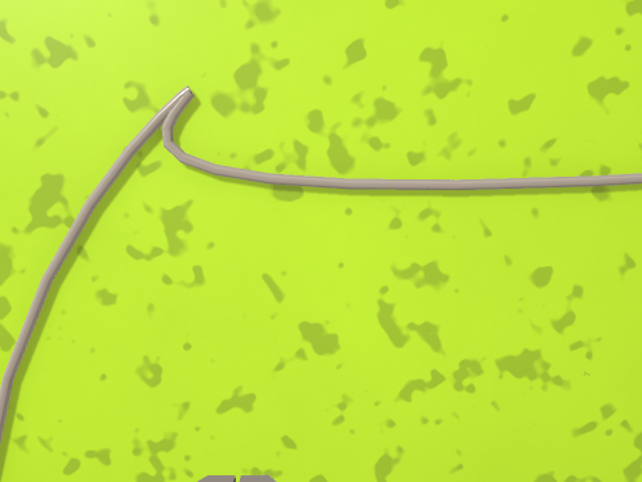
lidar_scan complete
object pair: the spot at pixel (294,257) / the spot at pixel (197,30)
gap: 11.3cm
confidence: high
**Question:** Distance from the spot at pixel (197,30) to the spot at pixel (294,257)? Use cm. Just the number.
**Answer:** 11.3

